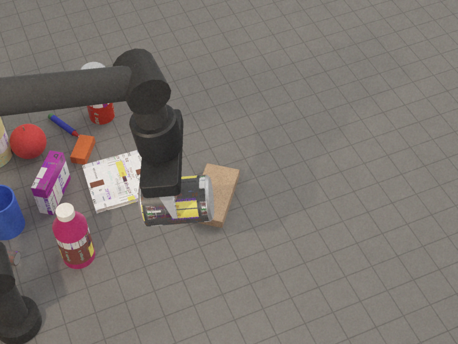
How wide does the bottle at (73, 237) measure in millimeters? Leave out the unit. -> 56
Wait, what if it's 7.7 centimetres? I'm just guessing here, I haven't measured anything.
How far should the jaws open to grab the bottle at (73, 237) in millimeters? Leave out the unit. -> 56
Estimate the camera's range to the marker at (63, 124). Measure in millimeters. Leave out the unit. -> 1475
